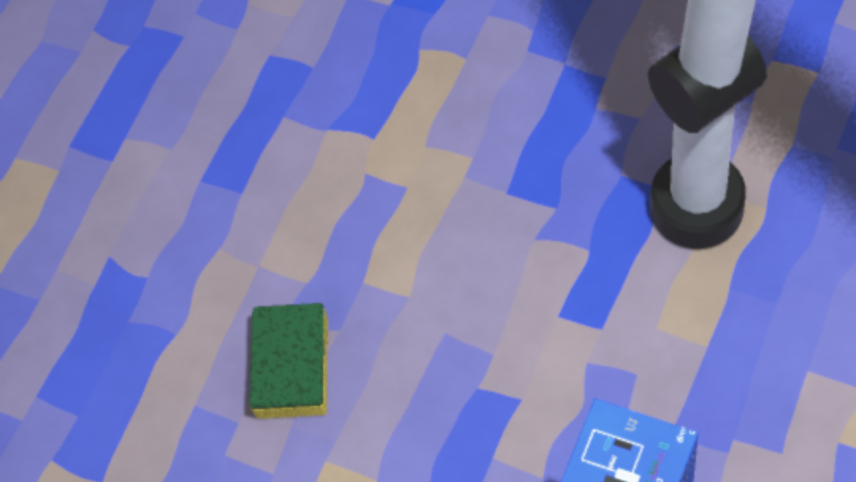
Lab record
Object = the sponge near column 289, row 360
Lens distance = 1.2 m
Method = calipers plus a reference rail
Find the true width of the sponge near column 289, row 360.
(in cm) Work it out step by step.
Distance ≈ 120.0 cm (from the question)
Opposite edges: (251, 360), (327, 360)
Span in the image = 327 − 251 = 76 px
Focal length ≈ 1750 px
Actual span = distance × span in the image ÷ focal length = 120.0 × 76 ÷ 1750 = 5.2 cm
